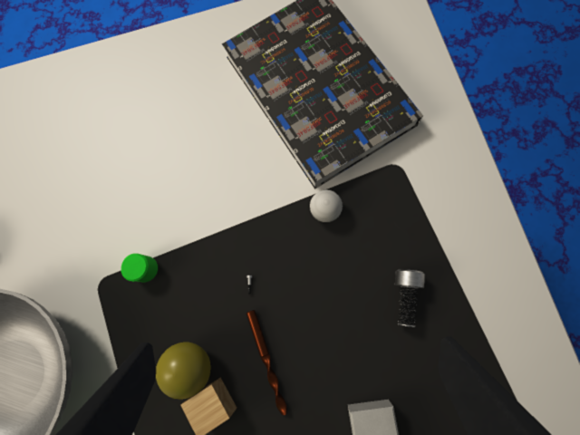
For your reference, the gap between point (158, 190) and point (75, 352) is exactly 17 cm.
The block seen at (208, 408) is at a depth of 30 cm.
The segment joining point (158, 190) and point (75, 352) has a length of 17 cm.
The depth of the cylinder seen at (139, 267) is 34 cm.
